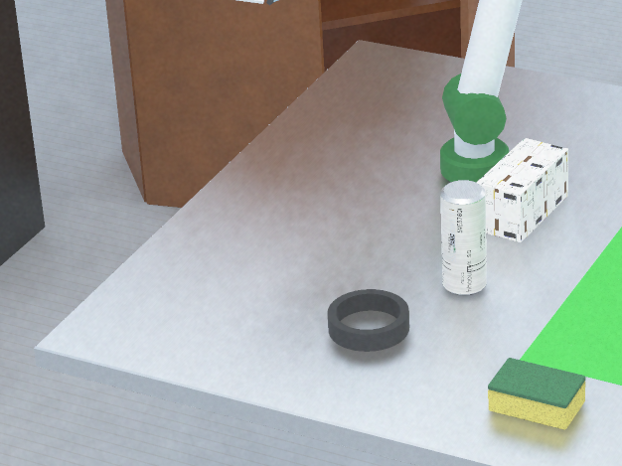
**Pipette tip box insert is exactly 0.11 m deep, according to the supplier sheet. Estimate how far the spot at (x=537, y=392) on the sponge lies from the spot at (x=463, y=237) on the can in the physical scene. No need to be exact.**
0.3 m

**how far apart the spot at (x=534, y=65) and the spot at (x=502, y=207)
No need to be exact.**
1.9 m

